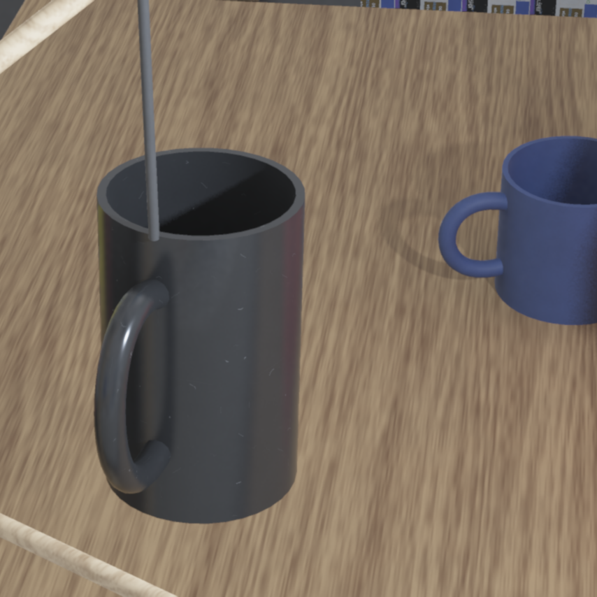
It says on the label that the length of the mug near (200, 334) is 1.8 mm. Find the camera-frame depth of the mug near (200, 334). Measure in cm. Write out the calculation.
1.8 mm can't be right, so I'll go by the picture.
Actual size ≈ 12.7 cm
Edges: (196, 523), (201, 148)
Size in pixels = √((201 − 196)² + (523 − 148)²) = 375 px
Focal length ≈ 1930 px
Distance = focal length × actual size ÷ size in pixels = 1930 × 12.7 ÷ 375 = 65.4 cm
